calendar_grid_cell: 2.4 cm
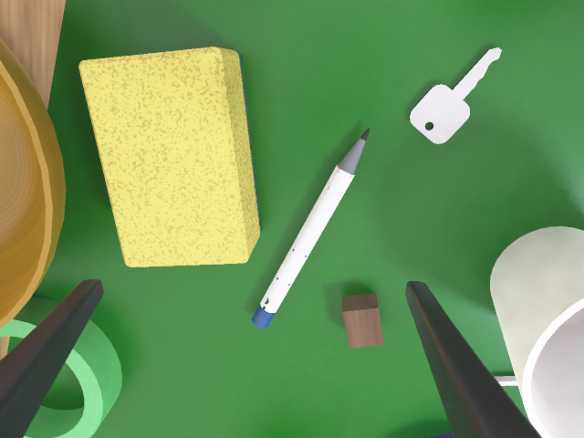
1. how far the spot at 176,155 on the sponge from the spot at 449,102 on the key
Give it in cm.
12.6 cm.
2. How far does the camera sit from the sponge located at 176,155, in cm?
18.1 cm.
